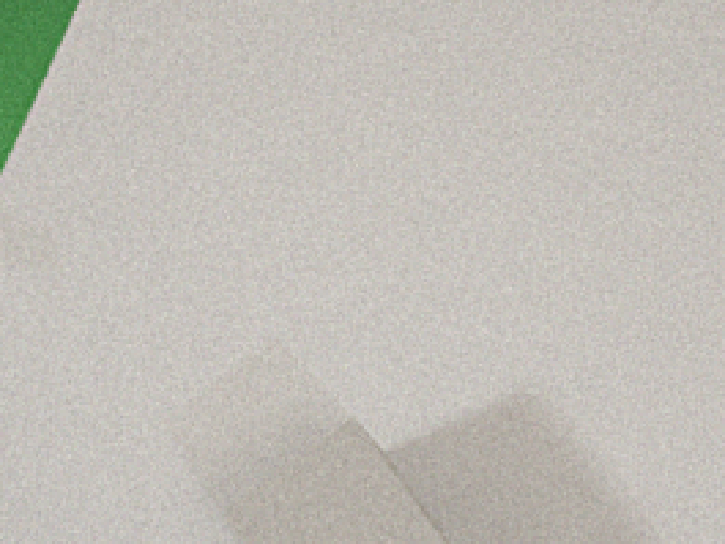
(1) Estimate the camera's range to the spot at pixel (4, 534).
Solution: About 287 millimetres.
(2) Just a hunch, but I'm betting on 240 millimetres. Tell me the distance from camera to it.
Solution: About 287 millimetres.
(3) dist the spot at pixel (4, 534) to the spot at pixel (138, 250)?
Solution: About 80 millimetres.
